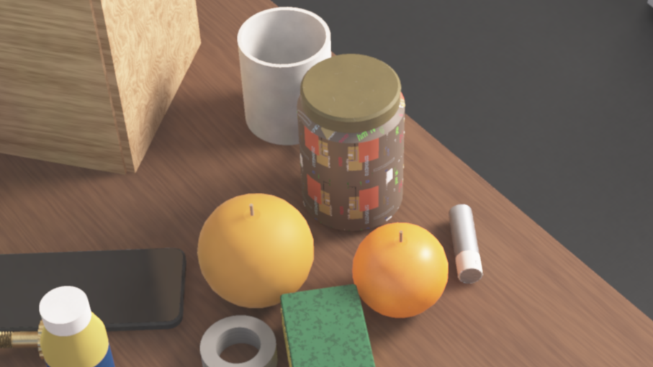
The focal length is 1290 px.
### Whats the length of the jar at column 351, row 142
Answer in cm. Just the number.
13.6

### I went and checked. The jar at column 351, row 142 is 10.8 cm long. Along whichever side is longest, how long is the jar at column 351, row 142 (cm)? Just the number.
10.8

